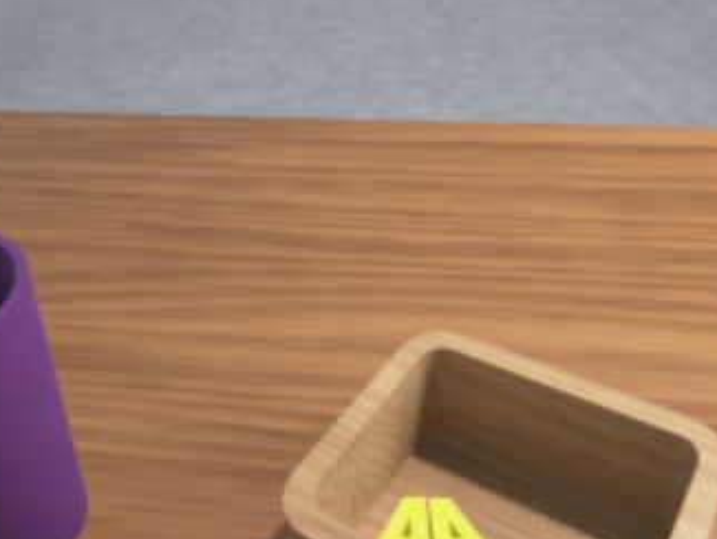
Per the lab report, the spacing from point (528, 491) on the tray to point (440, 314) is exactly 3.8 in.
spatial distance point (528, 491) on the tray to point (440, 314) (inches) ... 3.8
